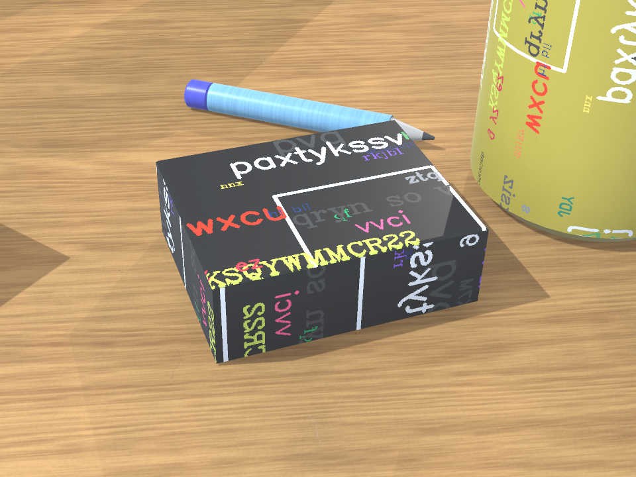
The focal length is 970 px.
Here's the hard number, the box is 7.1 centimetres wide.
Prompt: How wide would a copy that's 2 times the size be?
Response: 14.2 centimetres

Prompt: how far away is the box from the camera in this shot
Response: 21.8 centimetres

